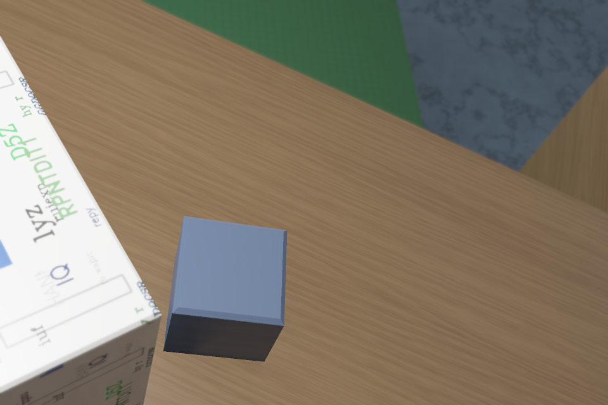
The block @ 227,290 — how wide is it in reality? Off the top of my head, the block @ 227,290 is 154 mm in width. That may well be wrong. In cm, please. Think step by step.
Distance from the camera ≈ 20.3 cm
Opposite edges: (171, 283), (284, 297)
Apparent size = √((284 − 171)² + (297 − 283)²) = 114 px
Focal length ≈ 750 px
Real size = distance from the camera × apparent size / focal length = 20.3 × 114 / 750 = 3.1 cm
